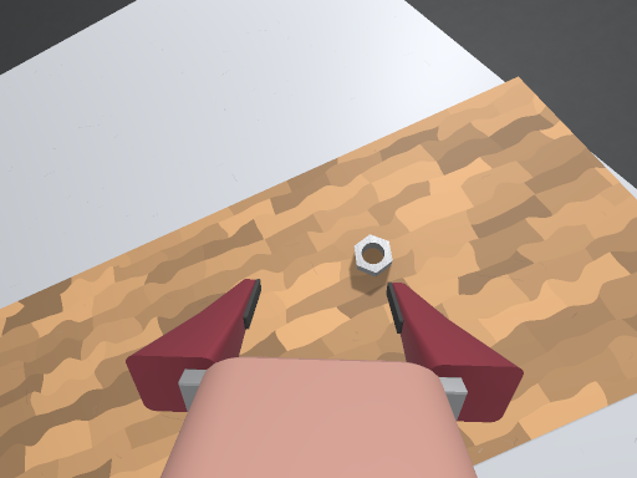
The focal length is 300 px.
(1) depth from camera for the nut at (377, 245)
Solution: 22.3 centimeters
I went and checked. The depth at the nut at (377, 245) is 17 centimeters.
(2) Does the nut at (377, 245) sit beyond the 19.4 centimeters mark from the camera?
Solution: nope
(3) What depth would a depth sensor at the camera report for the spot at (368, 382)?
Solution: 5.8 centimeters
